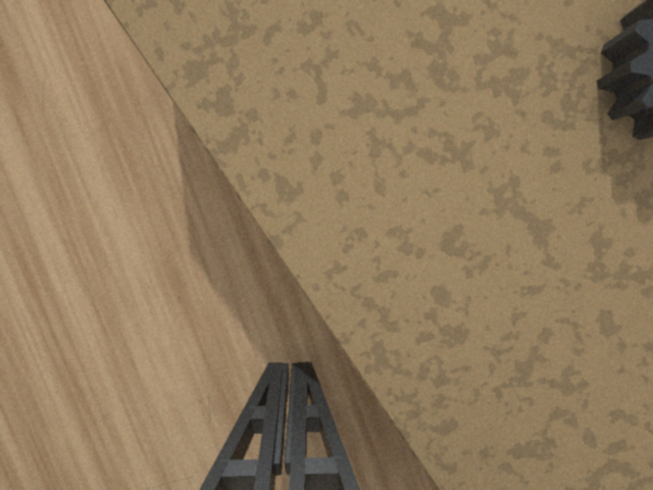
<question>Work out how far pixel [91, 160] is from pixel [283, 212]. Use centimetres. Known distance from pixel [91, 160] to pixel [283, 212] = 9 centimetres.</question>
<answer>9 centimetres</answer>
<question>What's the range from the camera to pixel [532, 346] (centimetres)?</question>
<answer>Roughly 8.1 centimetres</answer>
